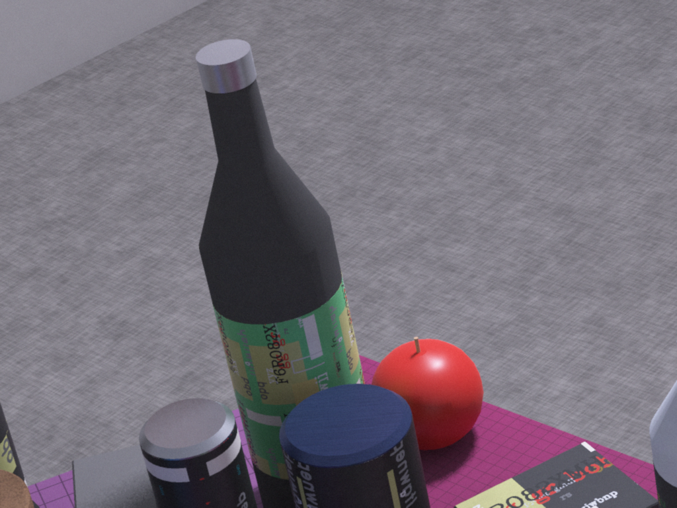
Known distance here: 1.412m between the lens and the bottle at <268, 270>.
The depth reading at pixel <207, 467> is 1.368m.
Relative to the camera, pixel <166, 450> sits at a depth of 1.365m.
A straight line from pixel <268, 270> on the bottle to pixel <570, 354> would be 2.144m long.
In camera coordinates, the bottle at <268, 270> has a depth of 1.412m.
